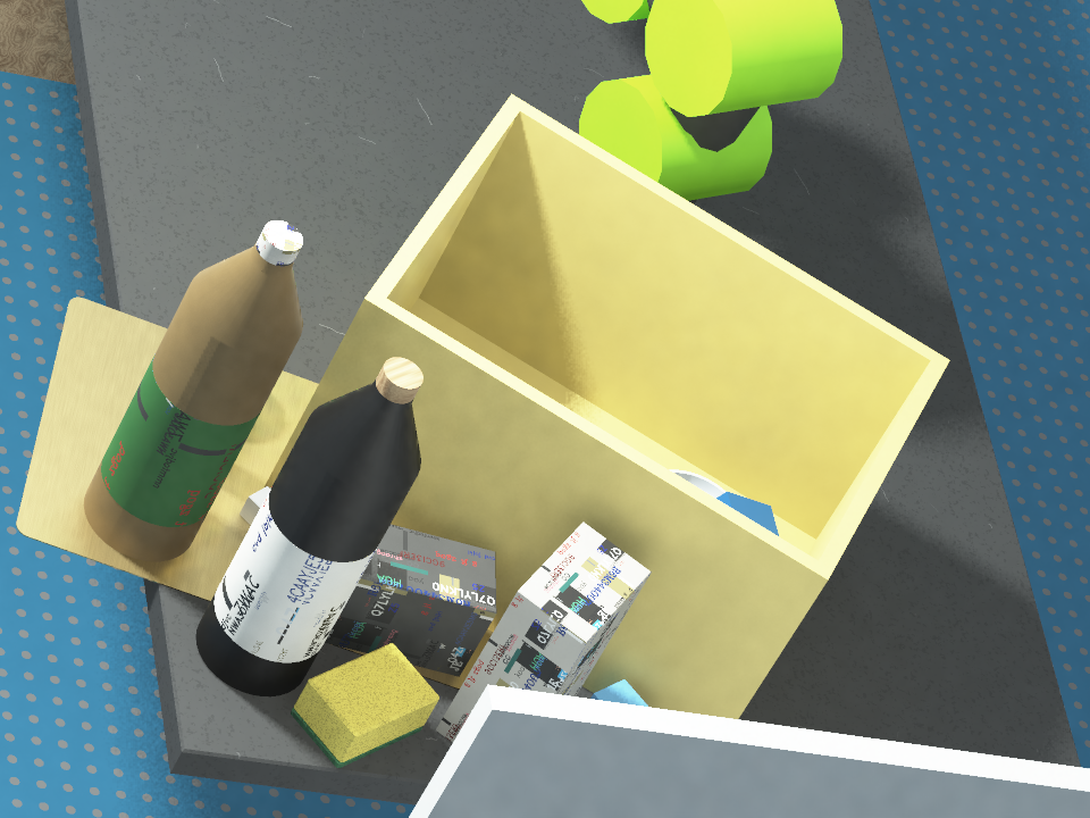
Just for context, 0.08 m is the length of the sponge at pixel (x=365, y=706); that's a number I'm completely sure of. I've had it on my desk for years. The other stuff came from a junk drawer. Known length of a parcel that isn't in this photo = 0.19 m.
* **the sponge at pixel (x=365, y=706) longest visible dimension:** 0.08 m
